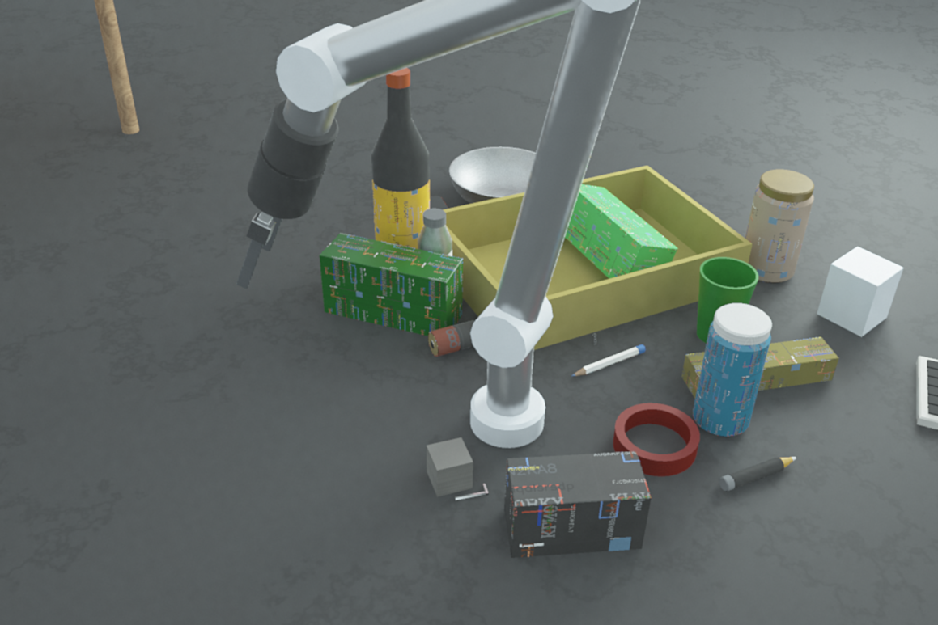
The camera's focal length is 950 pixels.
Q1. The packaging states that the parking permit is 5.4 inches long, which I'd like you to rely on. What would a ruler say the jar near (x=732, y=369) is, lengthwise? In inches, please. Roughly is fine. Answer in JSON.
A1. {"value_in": 6}

